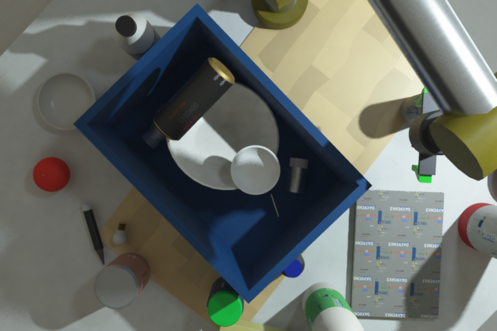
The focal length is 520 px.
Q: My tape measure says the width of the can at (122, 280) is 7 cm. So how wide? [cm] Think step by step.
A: Real size = 7.0 cm (given)
Answer: 7.0 cm
